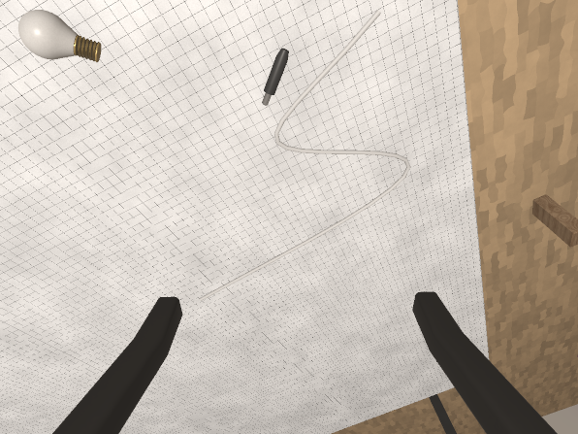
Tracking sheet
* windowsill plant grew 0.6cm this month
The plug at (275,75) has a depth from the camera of 28cm.
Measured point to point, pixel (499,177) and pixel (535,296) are 104cm apart.
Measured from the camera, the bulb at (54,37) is 23cm away.
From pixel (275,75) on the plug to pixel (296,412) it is 69cm.
